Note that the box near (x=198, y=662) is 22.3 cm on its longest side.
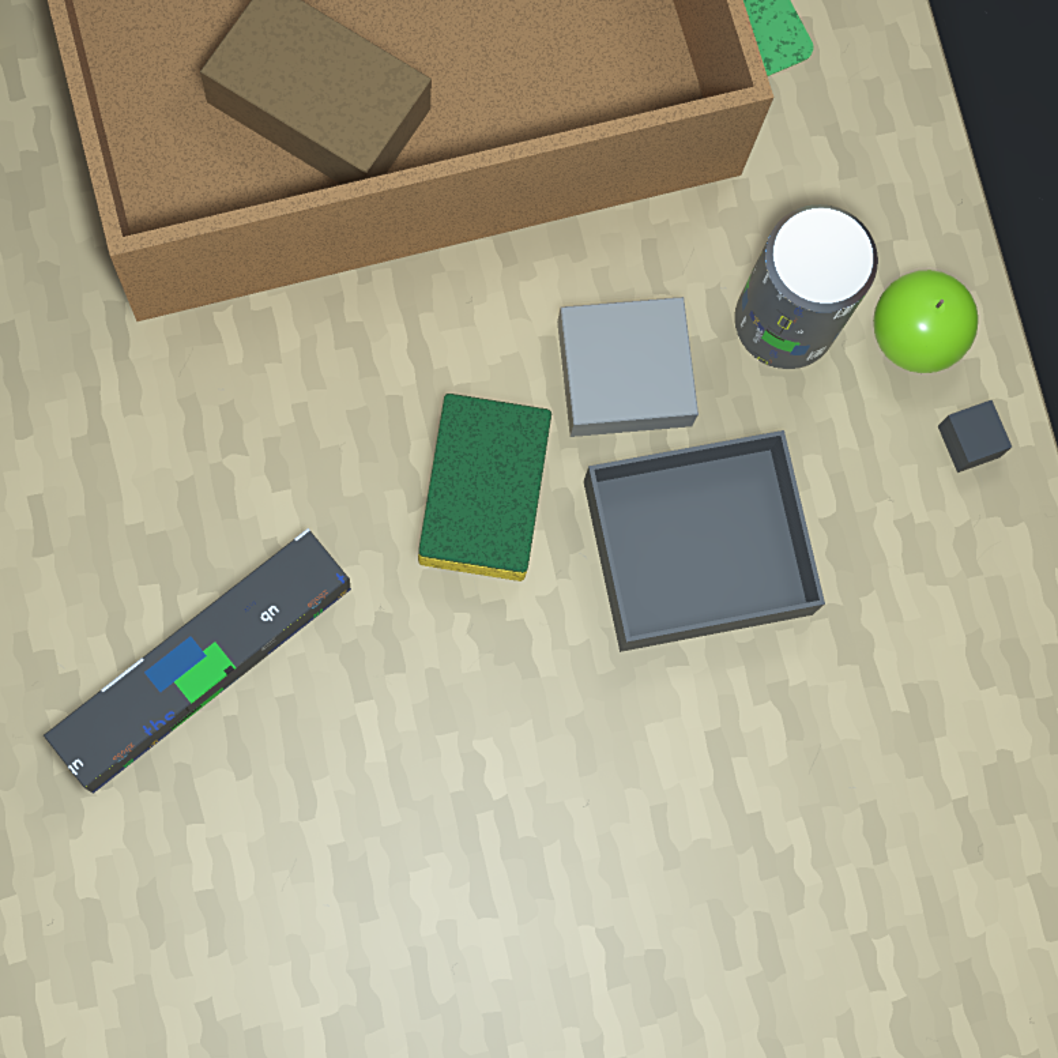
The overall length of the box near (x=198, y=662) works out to 22.3 cm.
